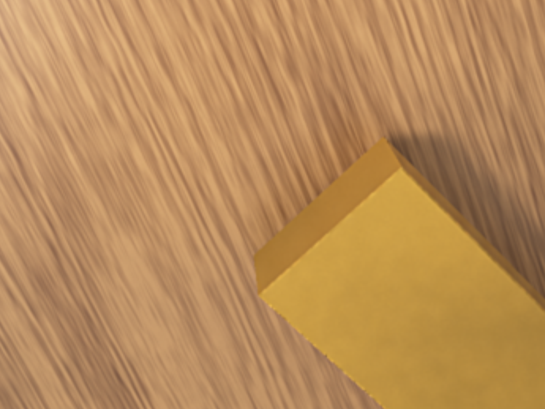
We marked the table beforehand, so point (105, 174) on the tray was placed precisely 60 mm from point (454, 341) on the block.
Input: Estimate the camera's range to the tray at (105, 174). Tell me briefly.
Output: The depth is 150 mm.
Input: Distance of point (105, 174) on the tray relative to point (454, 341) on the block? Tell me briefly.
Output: Based on your figure, 60 mm.
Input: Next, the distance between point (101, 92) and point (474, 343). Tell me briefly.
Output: It comes to 69 mm.
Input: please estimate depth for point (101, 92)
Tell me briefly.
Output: That's 145 mm.
